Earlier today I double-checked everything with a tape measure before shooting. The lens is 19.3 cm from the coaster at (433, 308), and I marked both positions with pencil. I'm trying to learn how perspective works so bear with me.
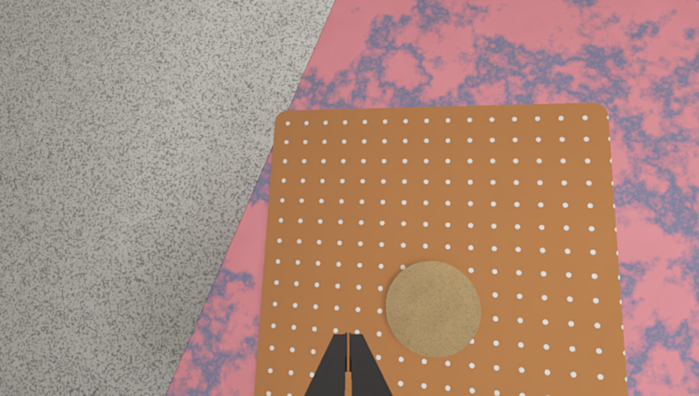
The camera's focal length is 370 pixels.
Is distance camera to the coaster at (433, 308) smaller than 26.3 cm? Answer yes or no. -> yes
